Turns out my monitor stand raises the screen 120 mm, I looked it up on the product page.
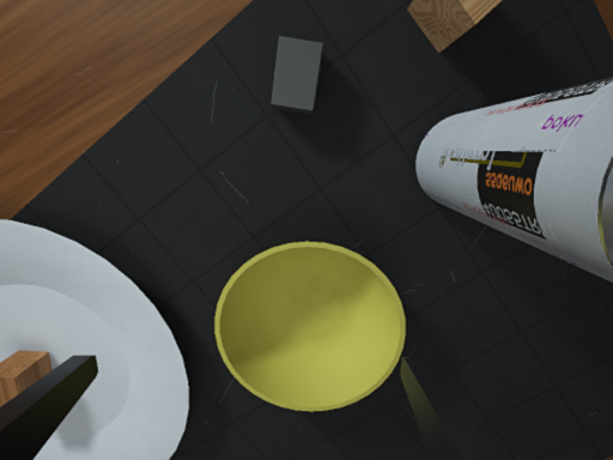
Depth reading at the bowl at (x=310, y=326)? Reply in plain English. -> Estimated at 214 mm.
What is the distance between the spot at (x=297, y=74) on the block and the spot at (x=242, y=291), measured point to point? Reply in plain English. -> Around 127 mm, point to point.
